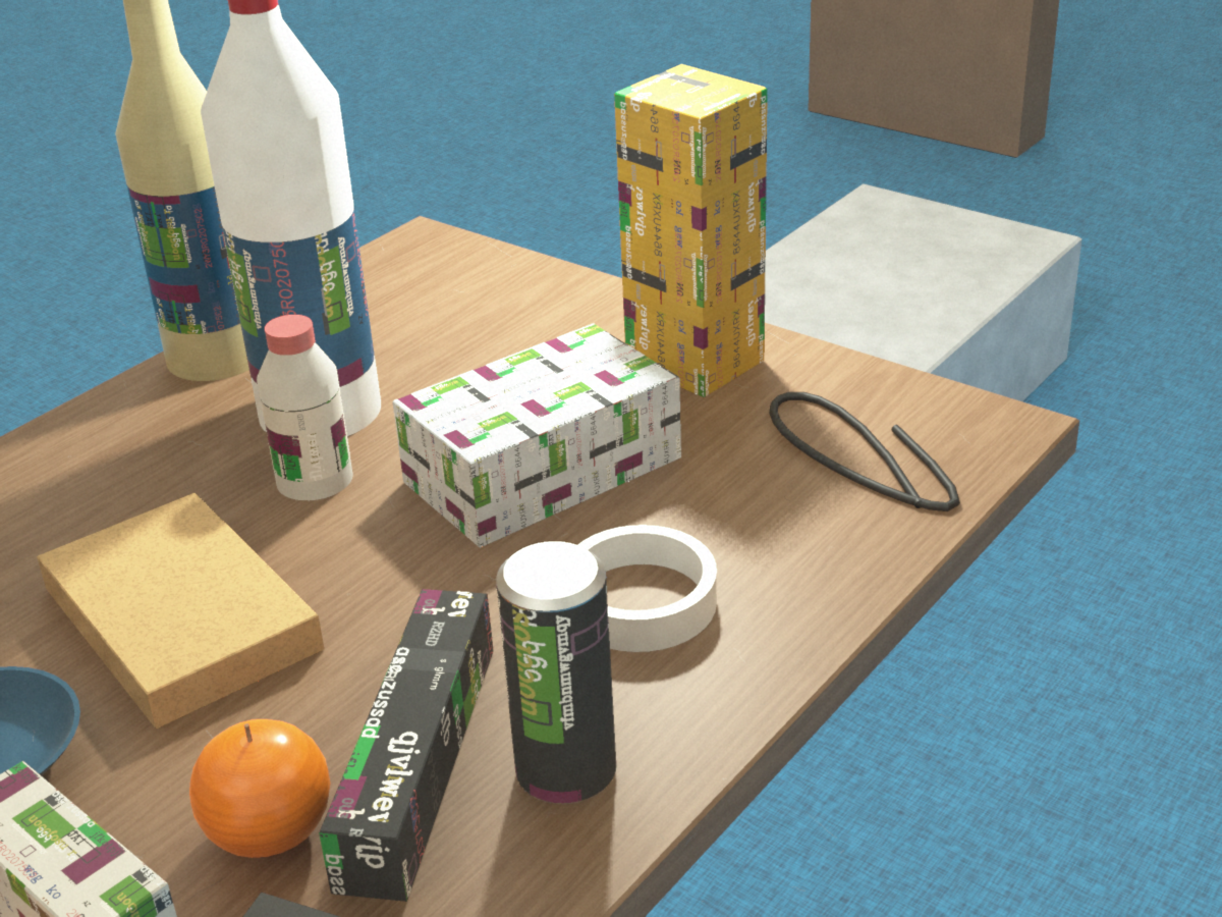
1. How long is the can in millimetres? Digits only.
138
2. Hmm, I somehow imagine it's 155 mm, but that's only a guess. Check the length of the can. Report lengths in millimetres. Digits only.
138
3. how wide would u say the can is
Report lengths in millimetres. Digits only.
51
